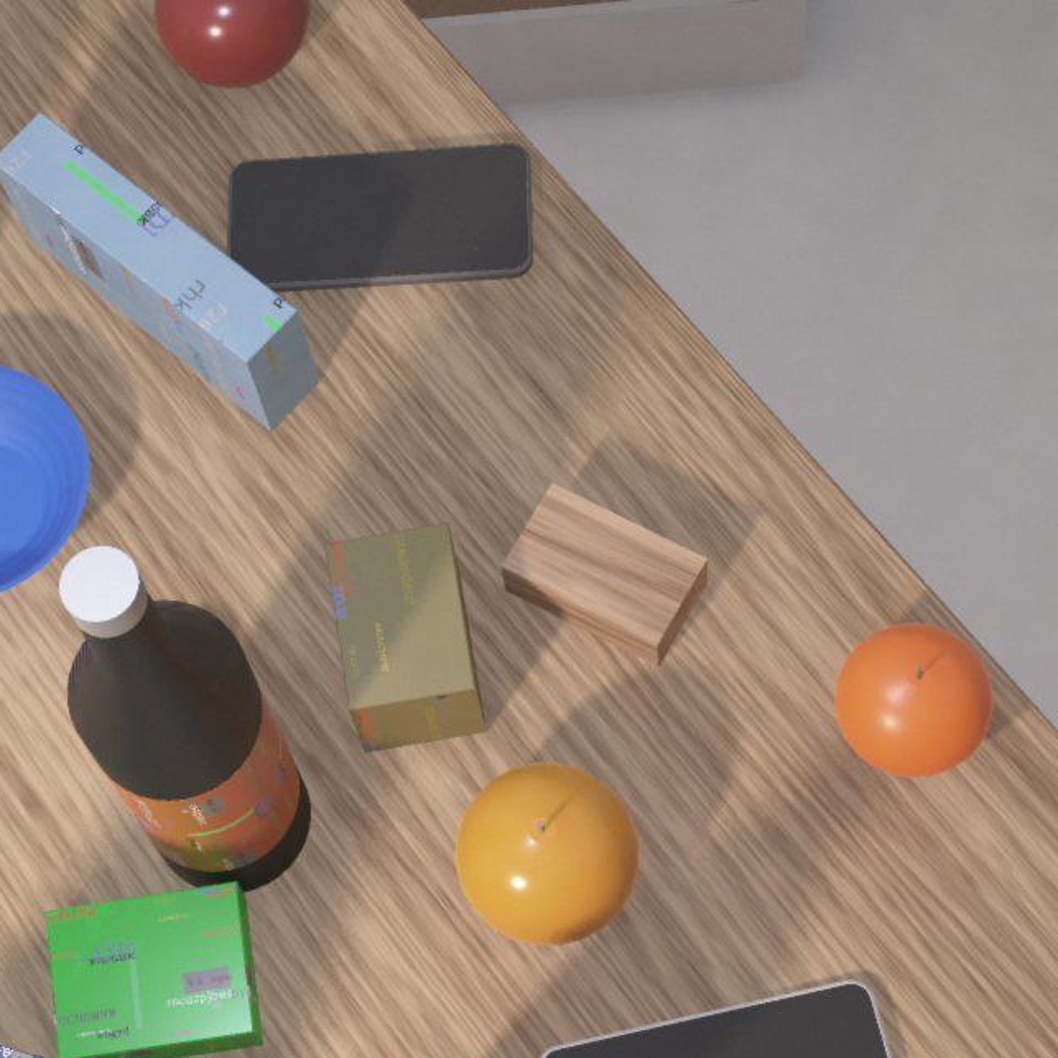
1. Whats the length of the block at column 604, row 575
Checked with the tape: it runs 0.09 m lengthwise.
0.09 m
